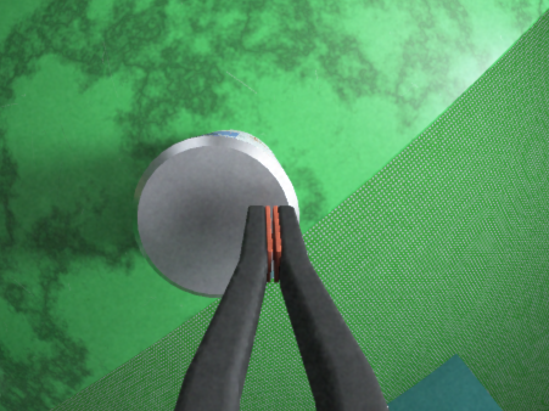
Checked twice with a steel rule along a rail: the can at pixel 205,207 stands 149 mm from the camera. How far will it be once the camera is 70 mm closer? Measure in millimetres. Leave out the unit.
79
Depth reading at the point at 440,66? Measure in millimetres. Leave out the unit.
247
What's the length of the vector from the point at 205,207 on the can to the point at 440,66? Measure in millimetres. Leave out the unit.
214
